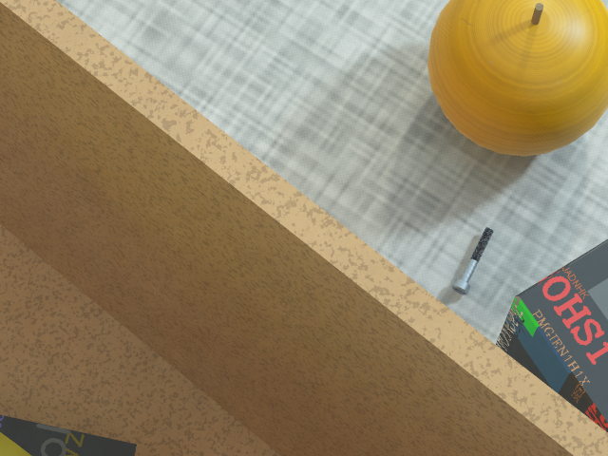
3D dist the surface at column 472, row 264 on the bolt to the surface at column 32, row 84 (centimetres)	21.3
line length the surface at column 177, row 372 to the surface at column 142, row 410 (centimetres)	1.6
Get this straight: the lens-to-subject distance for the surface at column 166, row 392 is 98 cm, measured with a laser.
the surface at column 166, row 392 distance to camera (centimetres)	98
